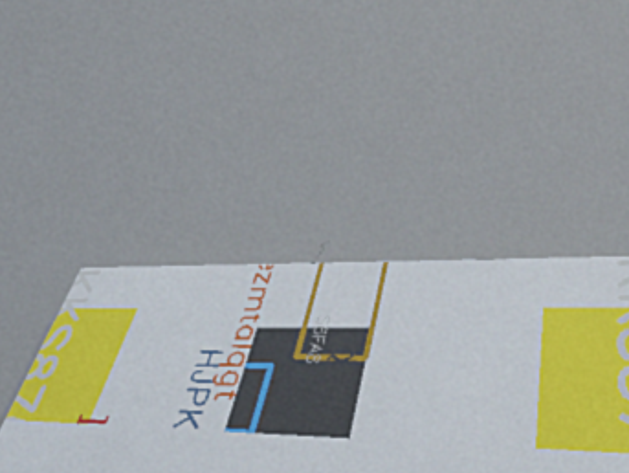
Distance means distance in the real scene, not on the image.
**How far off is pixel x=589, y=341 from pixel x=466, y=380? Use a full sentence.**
Going straight from pixel x=466, y=380 to pixel x=589, y=341 covers 26 mm.

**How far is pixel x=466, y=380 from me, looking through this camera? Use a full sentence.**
The depth at pixel x=466, y=380 is 160 mm.

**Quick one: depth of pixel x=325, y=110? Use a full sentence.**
Pixel x=325, y=110 is at a depth of 252 mm.

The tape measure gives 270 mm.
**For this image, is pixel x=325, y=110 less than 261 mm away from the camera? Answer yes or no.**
no

